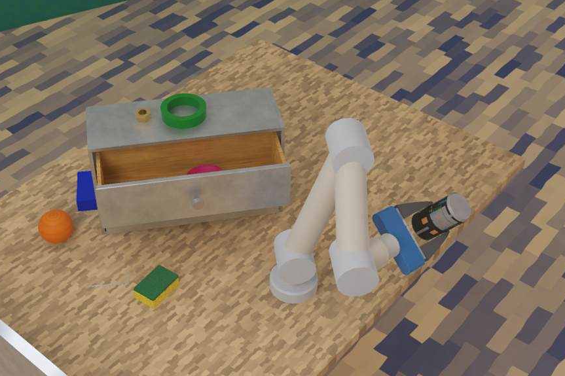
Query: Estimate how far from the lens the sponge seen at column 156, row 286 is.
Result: 1.85 m
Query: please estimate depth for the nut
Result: 1.92 m
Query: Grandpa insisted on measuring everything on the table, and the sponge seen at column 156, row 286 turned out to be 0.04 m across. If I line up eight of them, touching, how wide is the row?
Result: 0.32 m
